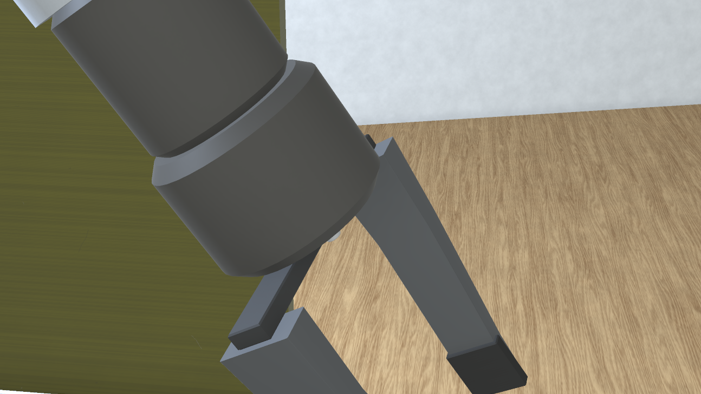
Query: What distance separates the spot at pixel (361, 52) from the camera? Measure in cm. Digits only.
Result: 358.3
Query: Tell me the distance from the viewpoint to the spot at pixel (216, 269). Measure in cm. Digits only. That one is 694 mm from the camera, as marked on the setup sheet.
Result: 69.4
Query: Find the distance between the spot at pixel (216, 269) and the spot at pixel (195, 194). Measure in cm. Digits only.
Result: 43.5
